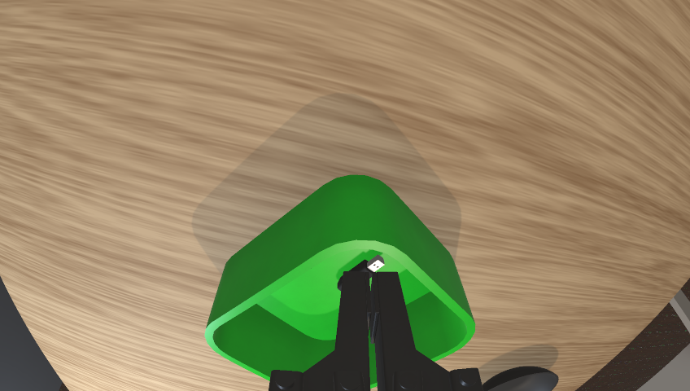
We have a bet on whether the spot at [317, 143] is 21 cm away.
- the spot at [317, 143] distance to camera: 24 cm
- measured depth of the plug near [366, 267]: 28 cm
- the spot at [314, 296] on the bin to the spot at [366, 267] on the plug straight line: 7 cm
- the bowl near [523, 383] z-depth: 45 cm
